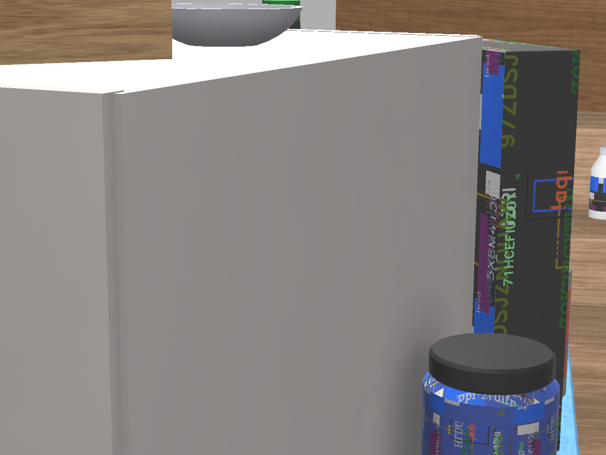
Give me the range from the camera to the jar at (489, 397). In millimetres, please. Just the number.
681

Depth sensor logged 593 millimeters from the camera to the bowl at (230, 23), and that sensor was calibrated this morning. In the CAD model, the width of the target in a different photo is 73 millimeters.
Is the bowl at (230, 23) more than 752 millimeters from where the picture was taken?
no

